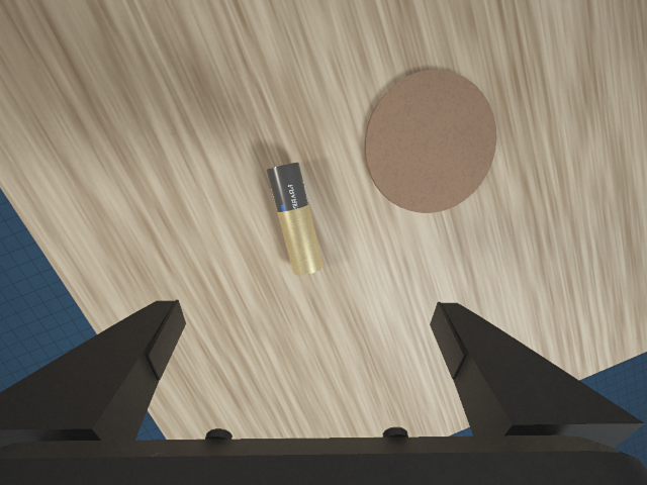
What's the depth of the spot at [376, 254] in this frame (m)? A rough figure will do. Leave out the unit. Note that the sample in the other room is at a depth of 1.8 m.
0.22
